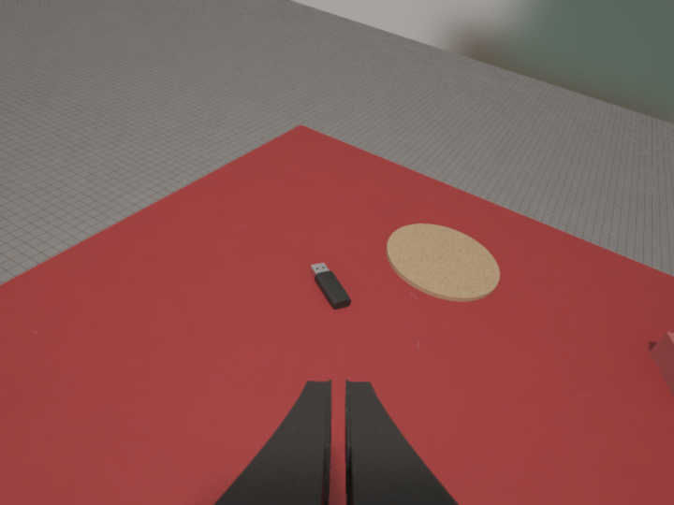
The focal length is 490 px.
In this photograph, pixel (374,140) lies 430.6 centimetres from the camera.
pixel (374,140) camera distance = 430.6 centimetres.
